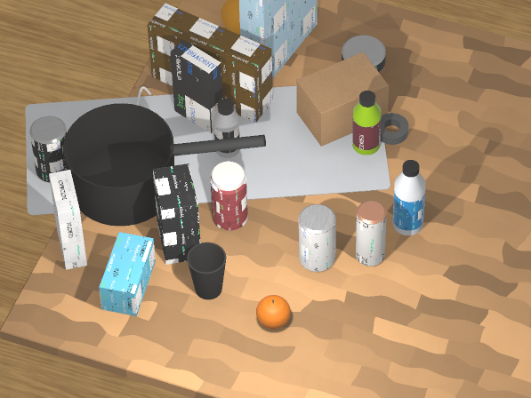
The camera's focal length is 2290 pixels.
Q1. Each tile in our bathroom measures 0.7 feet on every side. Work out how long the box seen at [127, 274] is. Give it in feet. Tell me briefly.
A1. Somewhere around 0.5 feet.

